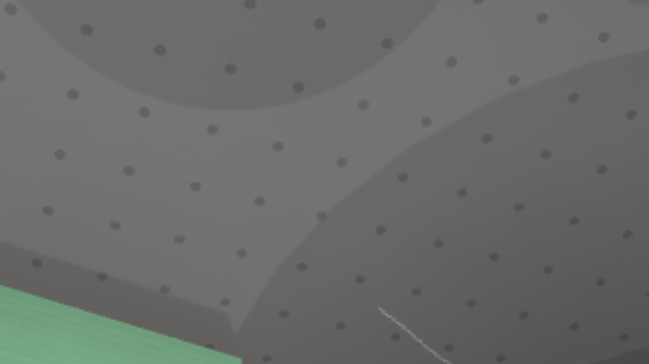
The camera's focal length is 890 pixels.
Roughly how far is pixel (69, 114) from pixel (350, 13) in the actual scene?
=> 51mm
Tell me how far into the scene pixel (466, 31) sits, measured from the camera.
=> 152mm
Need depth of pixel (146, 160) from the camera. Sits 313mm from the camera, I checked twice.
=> 313mm
